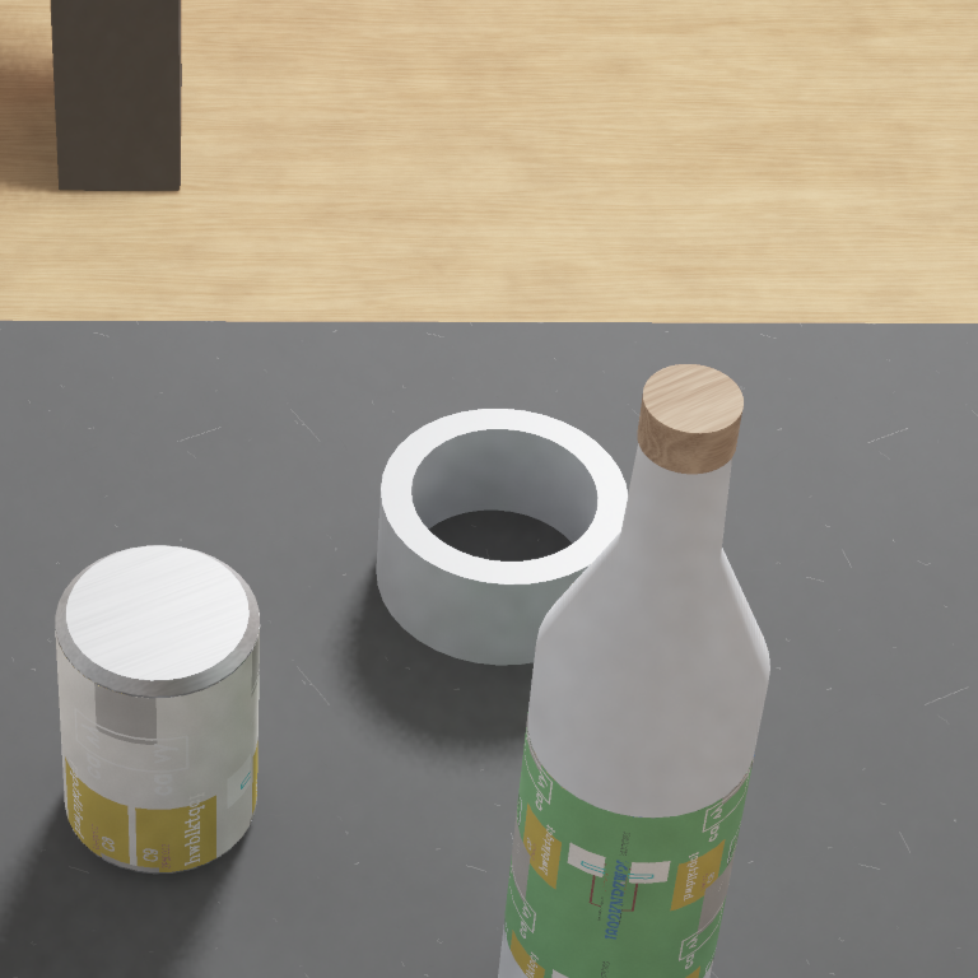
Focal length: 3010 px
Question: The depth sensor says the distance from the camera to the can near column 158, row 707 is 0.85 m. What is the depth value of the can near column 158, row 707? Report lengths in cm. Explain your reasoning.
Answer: Depth = 85.0 cm (given)
Answer: 85.0 cm
